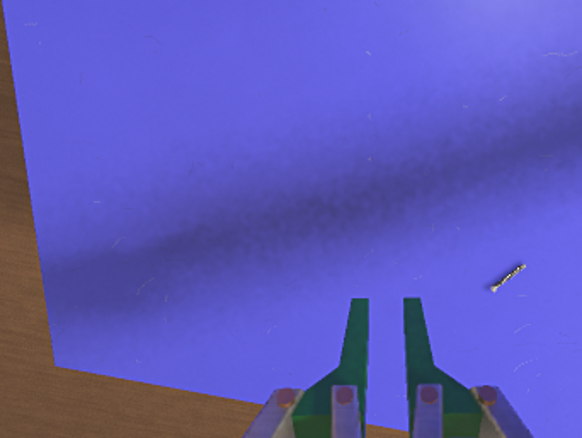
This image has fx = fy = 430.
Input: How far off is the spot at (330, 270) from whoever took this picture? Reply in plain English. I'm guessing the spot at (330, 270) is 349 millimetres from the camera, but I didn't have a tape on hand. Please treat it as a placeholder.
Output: I'd say 270 millimetres.
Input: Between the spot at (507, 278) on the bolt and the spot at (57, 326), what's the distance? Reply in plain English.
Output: The distance is about 302 millimetres.
